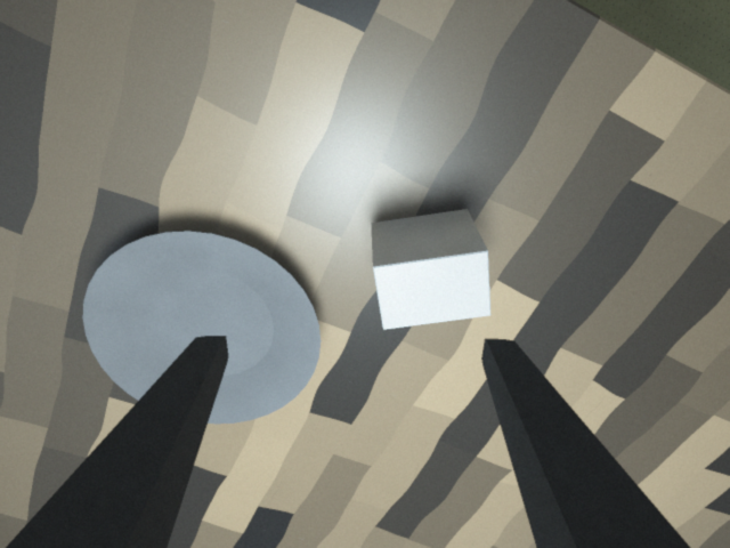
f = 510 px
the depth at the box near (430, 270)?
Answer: 12.6 inches.
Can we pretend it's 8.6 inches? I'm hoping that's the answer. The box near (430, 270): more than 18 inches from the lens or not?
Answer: No.
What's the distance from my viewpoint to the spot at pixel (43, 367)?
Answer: 17.5 inches.
